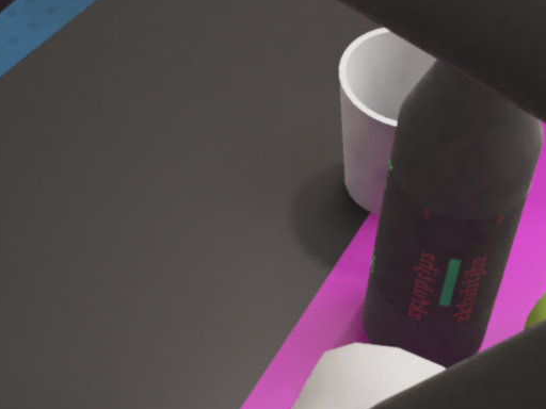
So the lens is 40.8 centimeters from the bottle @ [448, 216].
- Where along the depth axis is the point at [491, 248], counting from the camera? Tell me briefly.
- Depth: 42.3 centimeters.
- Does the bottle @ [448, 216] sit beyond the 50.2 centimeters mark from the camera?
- No
